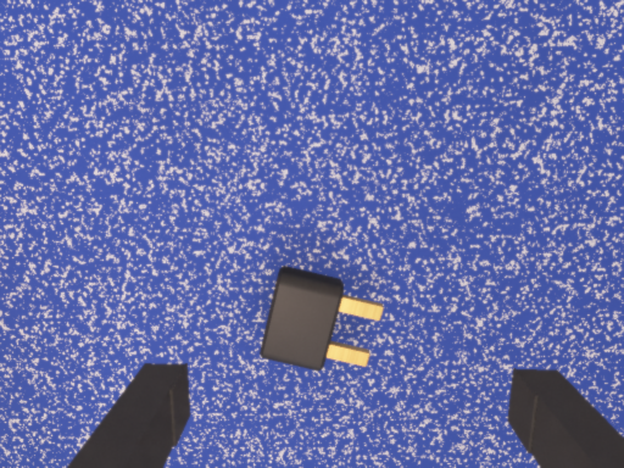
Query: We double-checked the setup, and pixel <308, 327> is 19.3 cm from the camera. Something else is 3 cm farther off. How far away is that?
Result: That comes to 22.3 cm.
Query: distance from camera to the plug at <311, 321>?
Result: It's 19.2 cm away.
